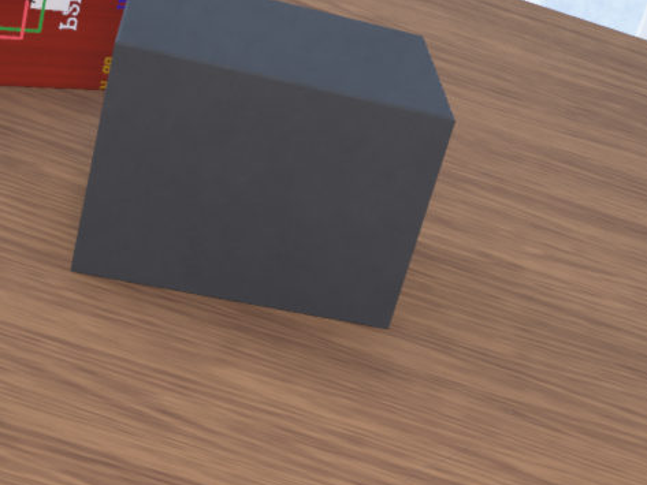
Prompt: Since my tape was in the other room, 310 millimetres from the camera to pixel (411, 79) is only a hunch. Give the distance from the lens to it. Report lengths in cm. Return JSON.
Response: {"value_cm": 39.1}

